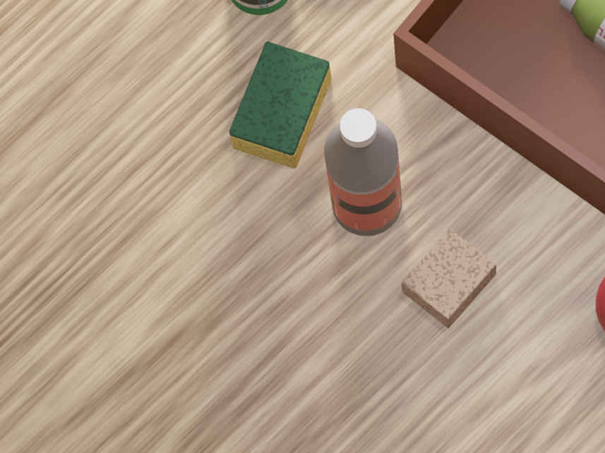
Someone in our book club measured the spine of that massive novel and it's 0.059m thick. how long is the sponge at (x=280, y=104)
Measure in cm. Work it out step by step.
Depth ≈ 246.3 cm
Edges: (259, 156), (301, 52)
Span in pixels = √((301 - 259)² + (156 - 52)²) = 112 px
Focal length ≈ 2750 px
True span = depth · span in pixels / focal length = 246.3 · 112 / 2750 = 10.0 cm
